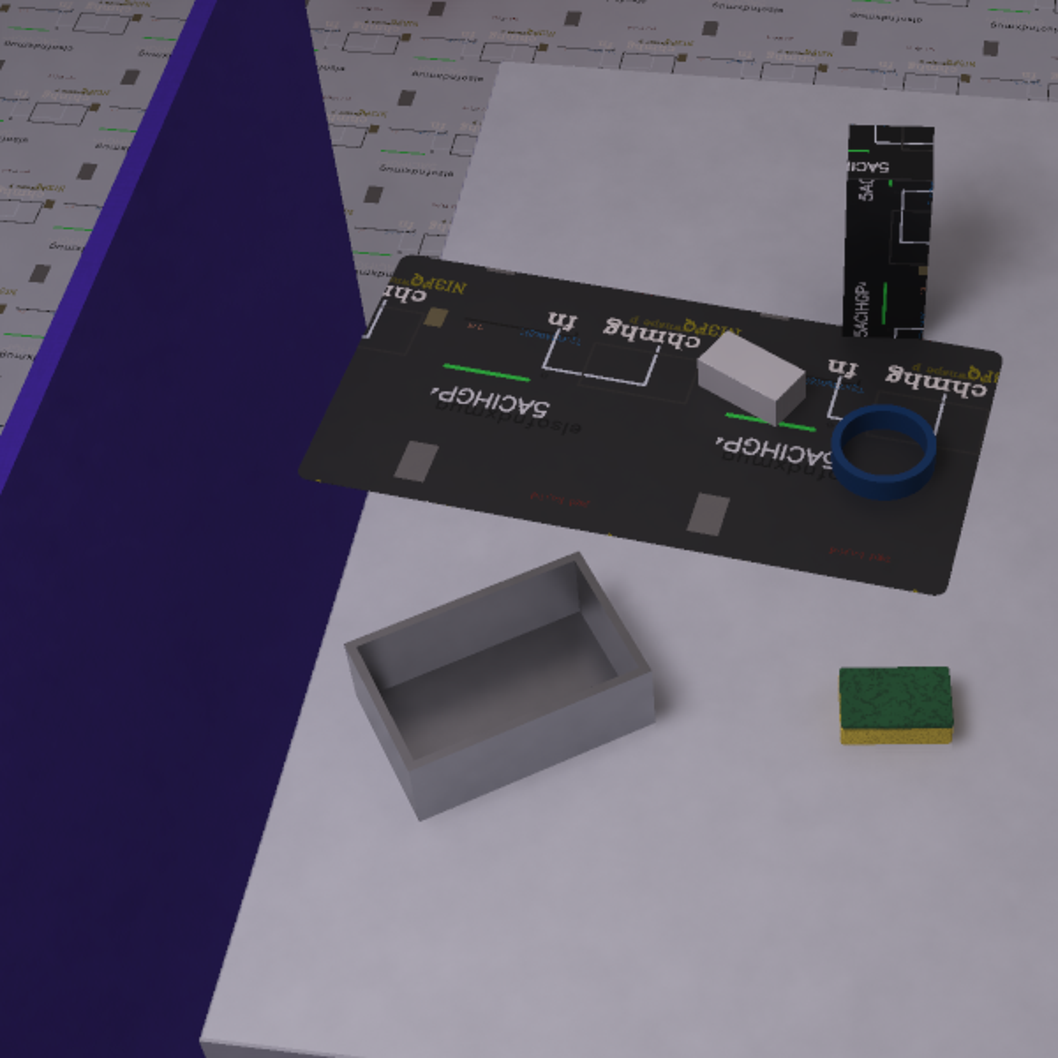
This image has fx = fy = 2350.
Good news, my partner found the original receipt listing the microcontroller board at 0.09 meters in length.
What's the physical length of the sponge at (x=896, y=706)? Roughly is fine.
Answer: 0.1 meters
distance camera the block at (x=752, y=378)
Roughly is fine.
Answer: 2.1 meters
